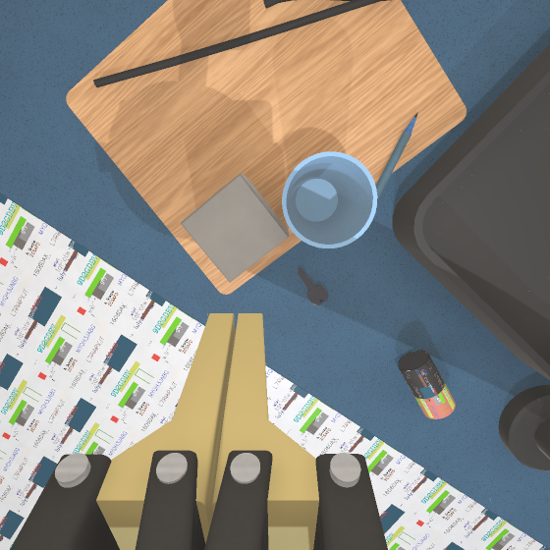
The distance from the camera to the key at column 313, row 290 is 360mm.
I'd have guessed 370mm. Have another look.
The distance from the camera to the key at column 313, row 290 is 360mm.
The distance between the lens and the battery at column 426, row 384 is 348mm.
